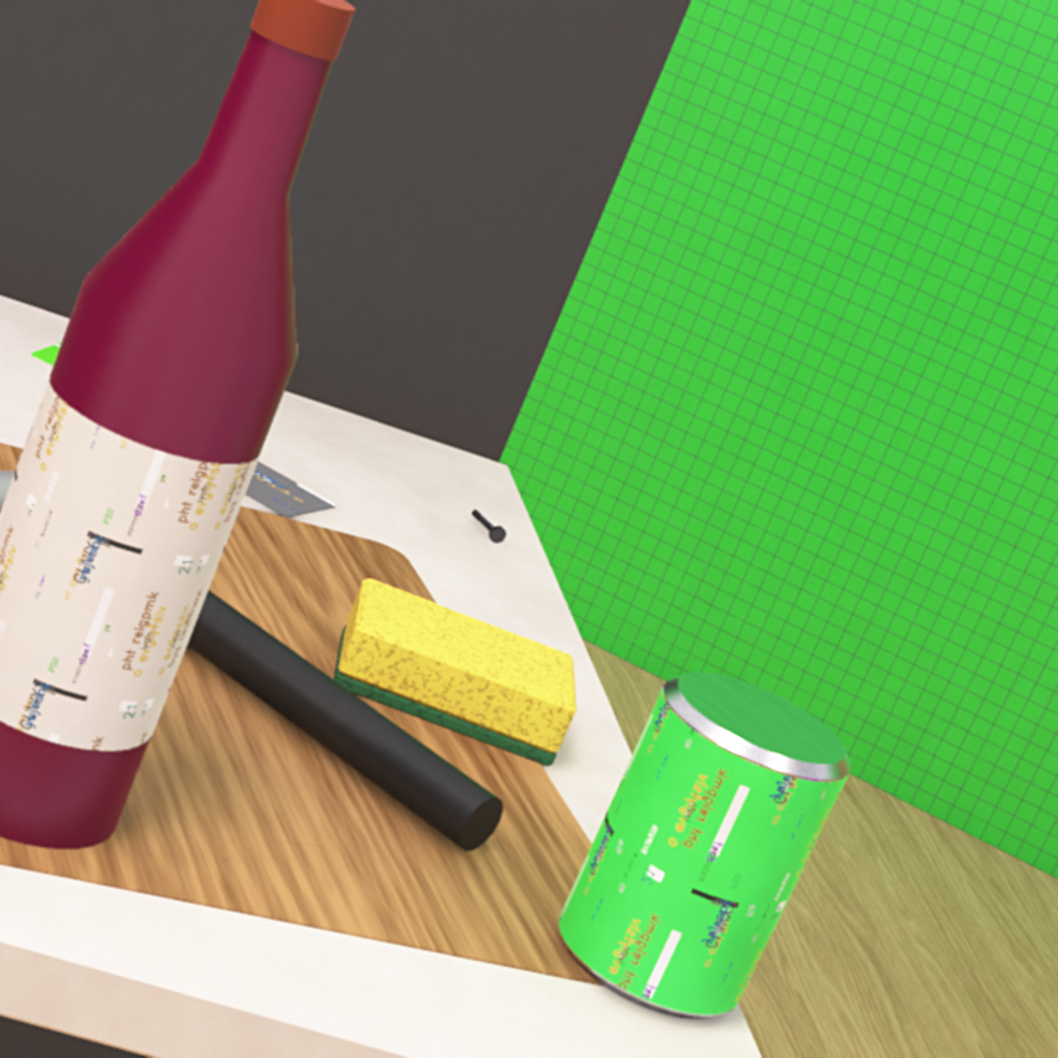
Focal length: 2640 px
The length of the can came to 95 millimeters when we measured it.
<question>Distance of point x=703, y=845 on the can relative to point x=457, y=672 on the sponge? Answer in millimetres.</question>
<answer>165</answer>
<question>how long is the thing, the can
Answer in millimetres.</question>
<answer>95</answer>
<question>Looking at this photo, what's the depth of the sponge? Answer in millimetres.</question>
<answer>867</answer>
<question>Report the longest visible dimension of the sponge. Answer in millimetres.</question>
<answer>81</answer>
